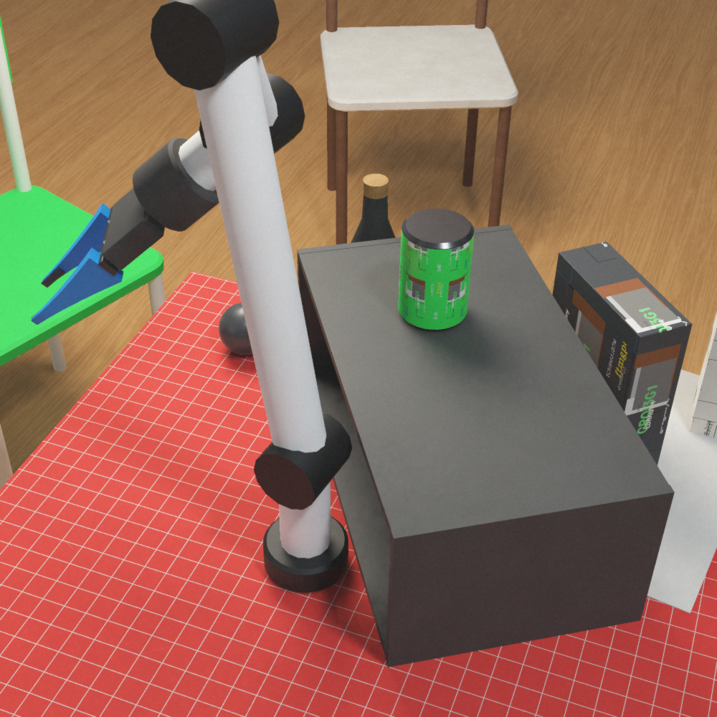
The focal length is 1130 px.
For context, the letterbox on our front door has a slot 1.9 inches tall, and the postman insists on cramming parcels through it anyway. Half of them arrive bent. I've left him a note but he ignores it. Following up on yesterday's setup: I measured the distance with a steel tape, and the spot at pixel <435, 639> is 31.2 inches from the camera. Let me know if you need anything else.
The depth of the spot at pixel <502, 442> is 30.9 inches.
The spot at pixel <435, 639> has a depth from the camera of 31.2 inches.
